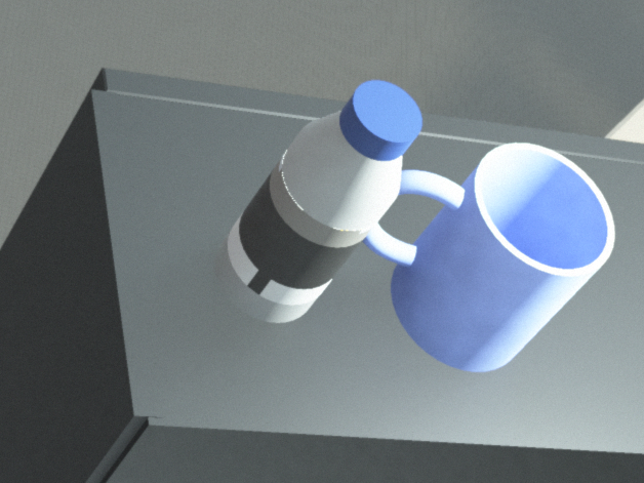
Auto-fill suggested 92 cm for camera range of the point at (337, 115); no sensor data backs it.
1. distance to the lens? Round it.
81 cm
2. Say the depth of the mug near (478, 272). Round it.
86 cm
